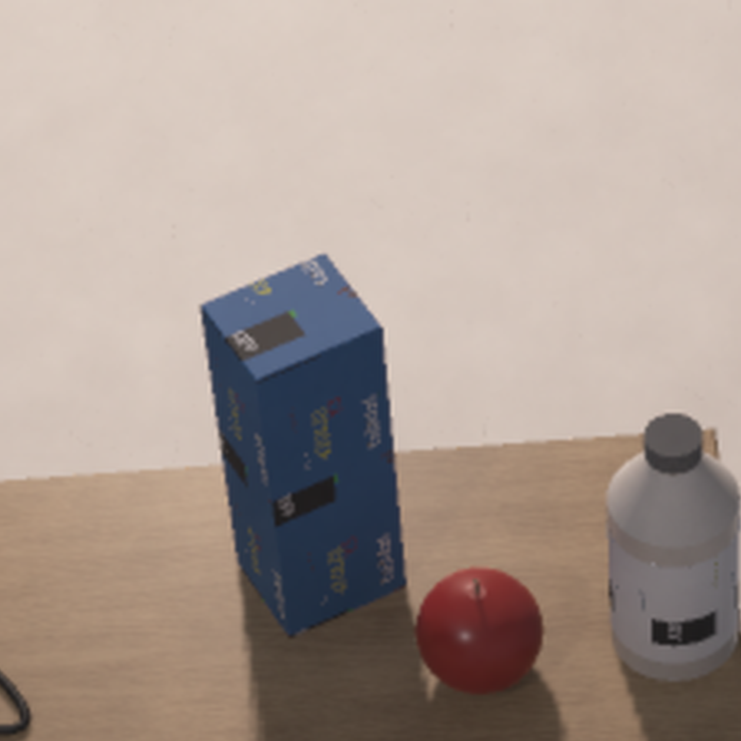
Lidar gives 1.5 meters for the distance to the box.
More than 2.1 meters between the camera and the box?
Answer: Nope
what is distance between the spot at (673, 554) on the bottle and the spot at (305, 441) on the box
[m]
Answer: 0.16 meters
